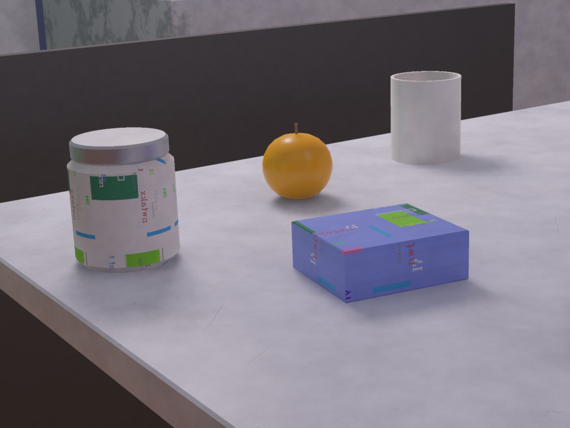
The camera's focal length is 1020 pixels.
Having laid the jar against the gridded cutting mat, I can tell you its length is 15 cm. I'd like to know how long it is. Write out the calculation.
Physical span = 15.0 cm (as stated)
Answer: 15.0 cm
